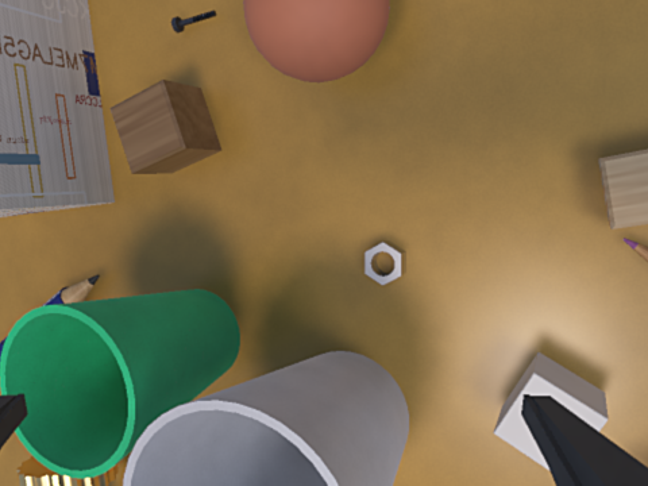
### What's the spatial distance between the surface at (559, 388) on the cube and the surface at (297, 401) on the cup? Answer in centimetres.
9.6 cm

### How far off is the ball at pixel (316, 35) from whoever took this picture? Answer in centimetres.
21.6 cm

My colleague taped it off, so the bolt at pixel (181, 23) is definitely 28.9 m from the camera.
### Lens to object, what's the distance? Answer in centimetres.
It looks closer to 28.9 cm, so I'd double-check that 28.9 m.

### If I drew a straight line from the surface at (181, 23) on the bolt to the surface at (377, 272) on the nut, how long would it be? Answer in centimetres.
15 cm

